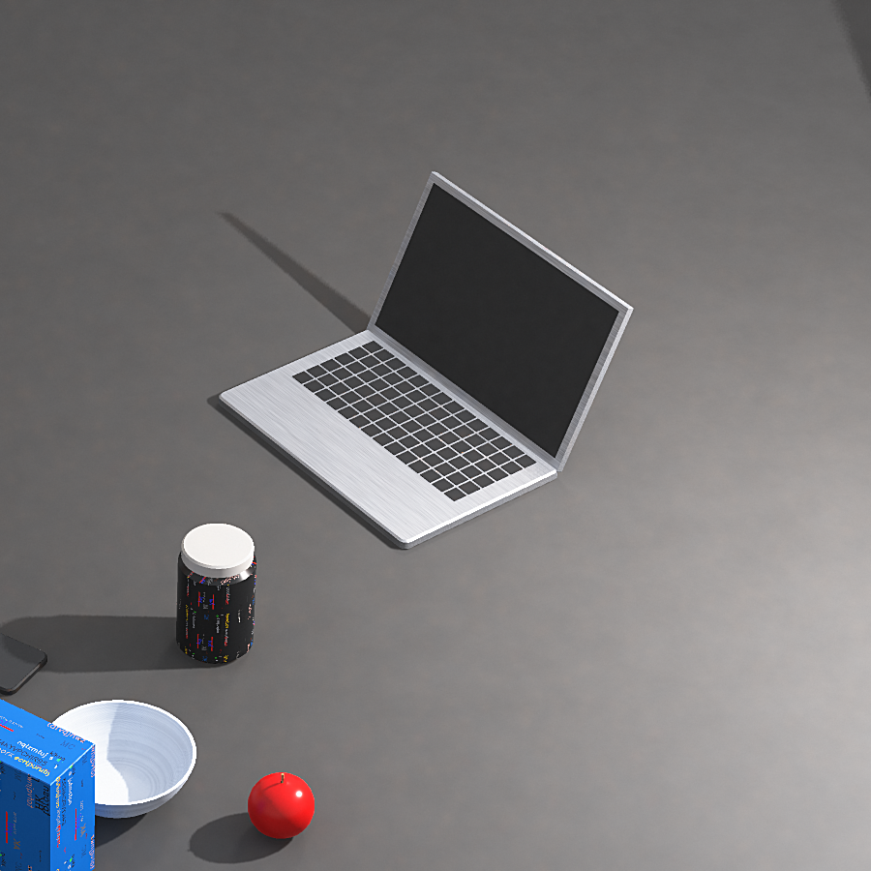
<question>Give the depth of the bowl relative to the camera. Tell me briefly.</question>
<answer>Maybe 3.52m.</answer>
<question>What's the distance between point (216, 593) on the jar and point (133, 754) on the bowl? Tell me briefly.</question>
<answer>I get 0.18m.</answer>
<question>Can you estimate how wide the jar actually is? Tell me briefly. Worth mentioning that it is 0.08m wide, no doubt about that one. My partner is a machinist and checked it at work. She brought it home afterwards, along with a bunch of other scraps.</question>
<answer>0.08m, going by the figure you gave.</answer>
